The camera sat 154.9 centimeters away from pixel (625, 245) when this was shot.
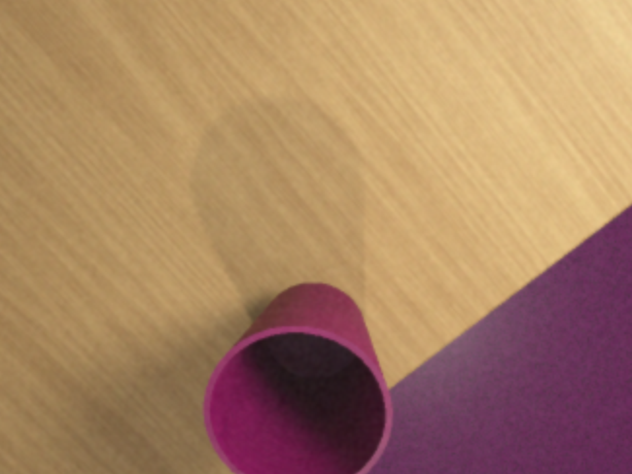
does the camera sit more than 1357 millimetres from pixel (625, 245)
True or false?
true
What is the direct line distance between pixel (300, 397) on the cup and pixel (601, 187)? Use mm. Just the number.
251
